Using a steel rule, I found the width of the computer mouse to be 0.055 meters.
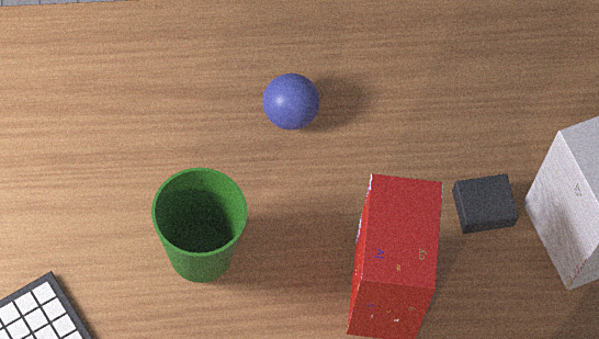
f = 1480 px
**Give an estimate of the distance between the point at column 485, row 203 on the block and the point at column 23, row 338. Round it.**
0.5 meters

